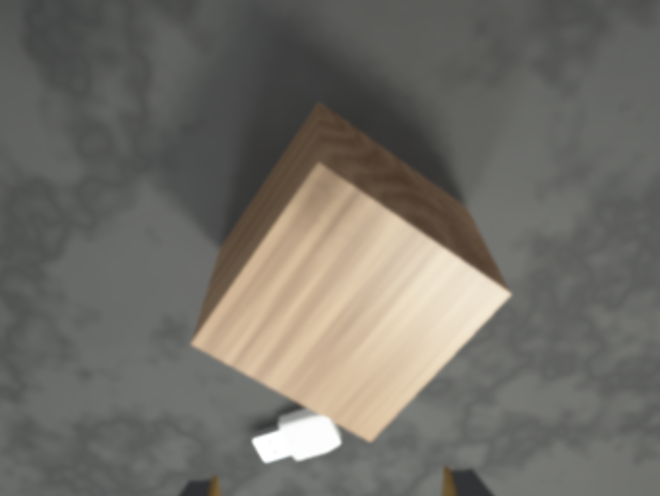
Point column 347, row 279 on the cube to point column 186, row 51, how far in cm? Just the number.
8.3
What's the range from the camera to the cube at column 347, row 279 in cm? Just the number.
16
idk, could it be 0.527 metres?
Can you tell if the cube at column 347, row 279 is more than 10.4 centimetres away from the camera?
Yes.
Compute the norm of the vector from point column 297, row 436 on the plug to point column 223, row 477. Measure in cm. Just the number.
4.2
